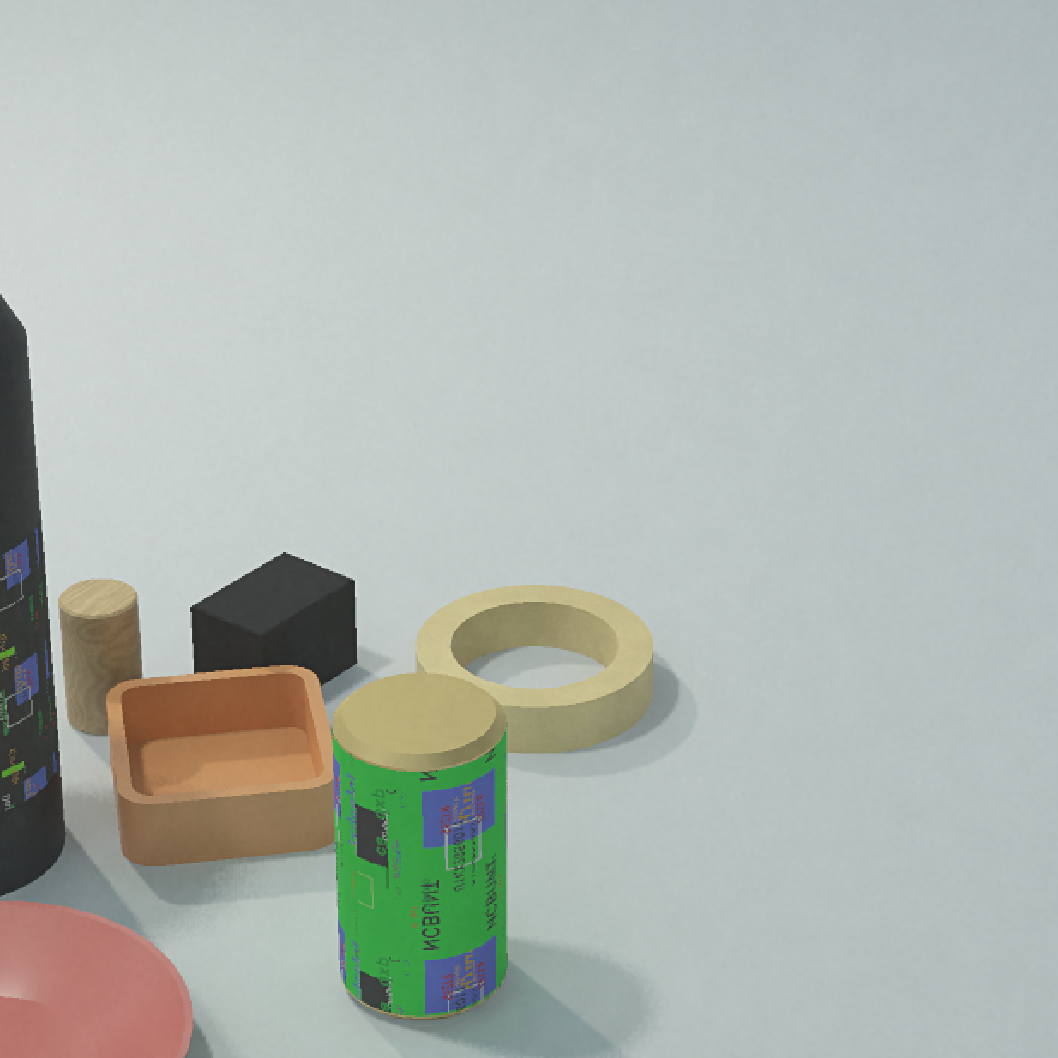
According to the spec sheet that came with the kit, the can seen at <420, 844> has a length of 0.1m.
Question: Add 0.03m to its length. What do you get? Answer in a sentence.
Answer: It works out to 0.13m.

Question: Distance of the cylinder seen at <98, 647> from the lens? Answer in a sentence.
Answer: The camera is 1.06m from the cylinder seen at <98, 647>.

